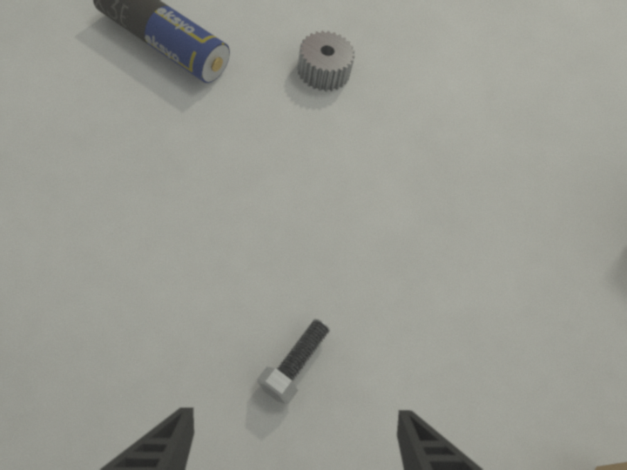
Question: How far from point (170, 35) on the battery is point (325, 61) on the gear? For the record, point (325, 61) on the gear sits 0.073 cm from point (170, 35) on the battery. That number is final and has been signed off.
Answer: It looks closer to 0.073 m, so I'd double-check that 0.073 cm.

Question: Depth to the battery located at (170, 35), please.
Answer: 0.252 m.

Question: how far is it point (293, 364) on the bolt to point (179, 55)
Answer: 0.152 m.

